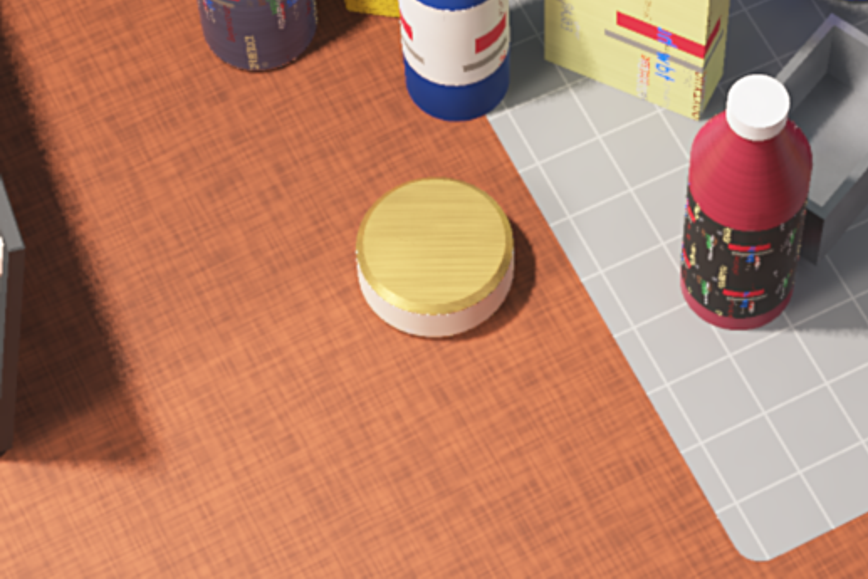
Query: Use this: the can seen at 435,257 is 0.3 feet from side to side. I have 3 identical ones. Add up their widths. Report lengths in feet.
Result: 0.9 feet
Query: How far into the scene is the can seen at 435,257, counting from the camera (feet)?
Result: 5.5 feet
